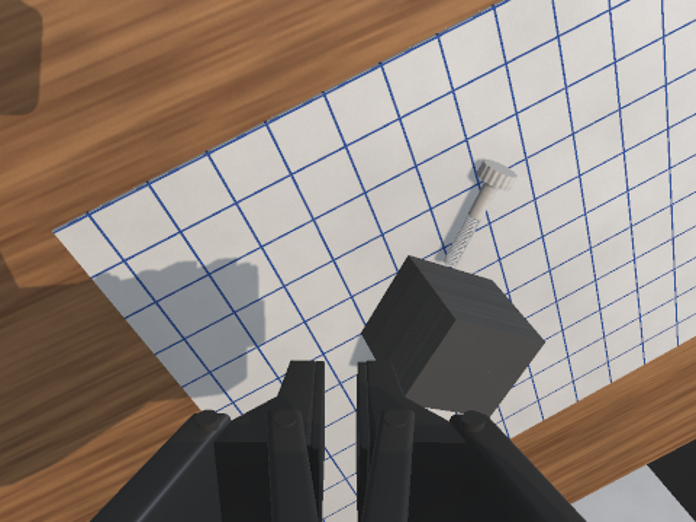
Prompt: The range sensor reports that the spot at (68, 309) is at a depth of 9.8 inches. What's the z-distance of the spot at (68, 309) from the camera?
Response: 9.8 inches

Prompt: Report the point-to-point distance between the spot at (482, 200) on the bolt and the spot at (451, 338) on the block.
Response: 2.2 inches

